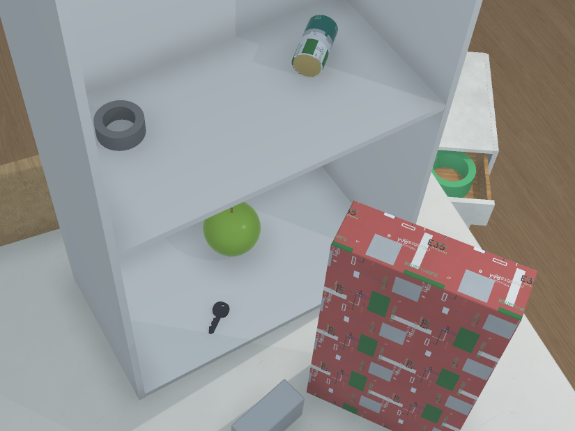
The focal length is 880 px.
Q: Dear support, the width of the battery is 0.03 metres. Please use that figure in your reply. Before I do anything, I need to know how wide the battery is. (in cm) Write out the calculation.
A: Real span = 3.0 cm (from the question)
So the width is 3.0 cm.
